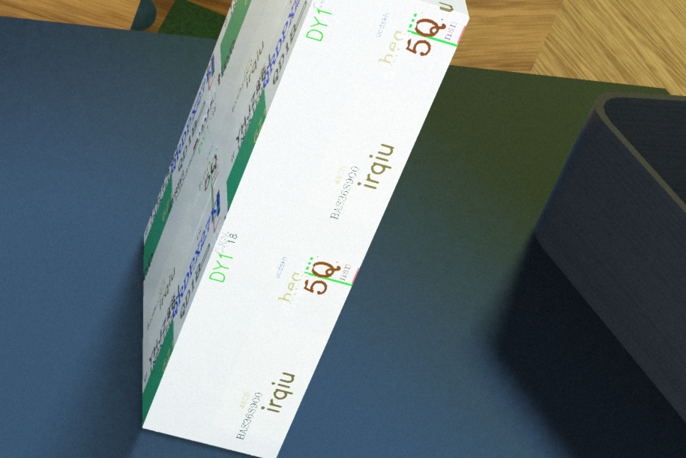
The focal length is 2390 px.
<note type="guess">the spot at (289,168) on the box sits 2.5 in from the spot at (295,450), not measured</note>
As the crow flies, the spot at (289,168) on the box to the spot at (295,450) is 5.8 in.
